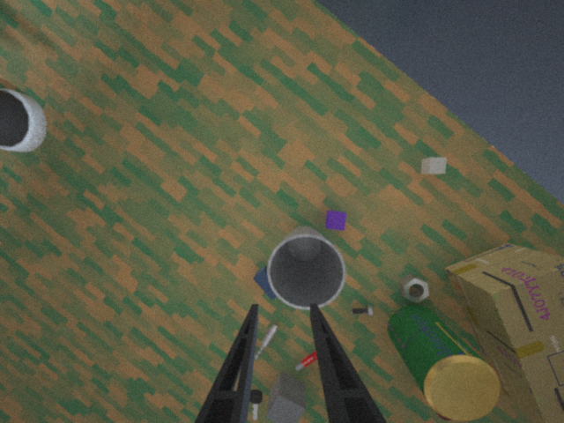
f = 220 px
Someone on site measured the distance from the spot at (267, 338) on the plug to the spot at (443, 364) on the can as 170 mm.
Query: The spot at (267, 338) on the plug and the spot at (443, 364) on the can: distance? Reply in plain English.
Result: 170 mm
